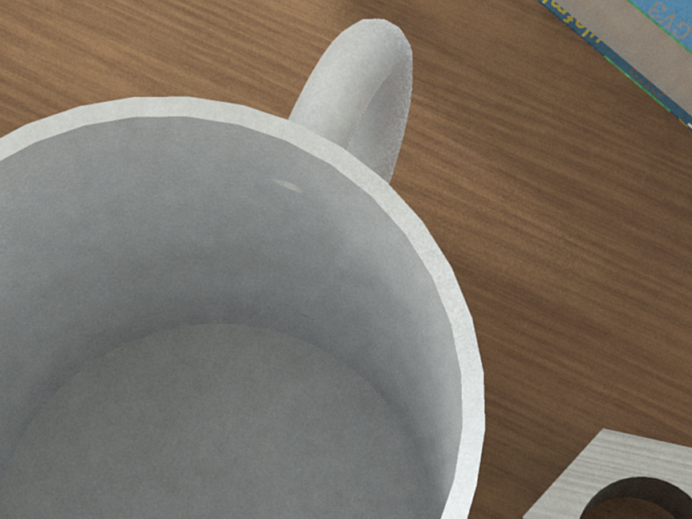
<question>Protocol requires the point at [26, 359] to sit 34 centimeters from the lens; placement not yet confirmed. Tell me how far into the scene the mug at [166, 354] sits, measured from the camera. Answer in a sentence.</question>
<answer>Its depth is about 37.9 centimeters.</answer>
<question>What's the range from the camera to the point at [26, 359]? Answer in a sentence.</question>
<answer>It's 34.9 centimeters away.</answer>
